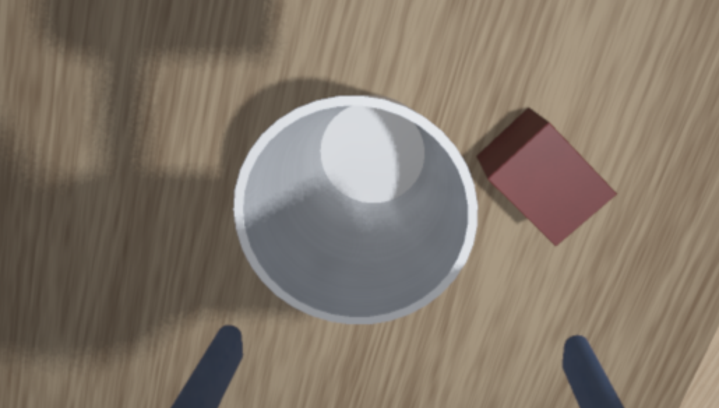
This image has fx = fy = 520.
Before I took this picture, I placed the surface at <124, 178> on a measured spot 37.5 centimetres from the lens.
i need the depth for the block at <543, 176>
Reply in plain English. 29.2 centimetres from the camera.
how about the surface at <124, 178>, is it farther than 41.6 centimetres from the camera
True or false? false
